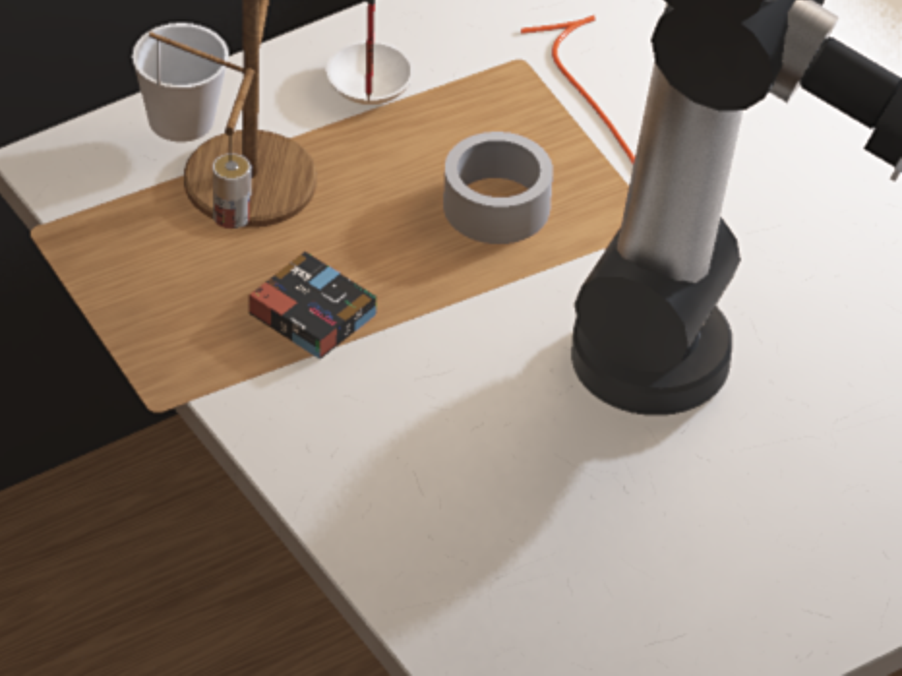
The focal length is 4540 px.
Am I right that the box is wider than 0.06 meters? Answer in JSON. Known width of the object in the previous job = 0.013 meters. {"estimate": true}
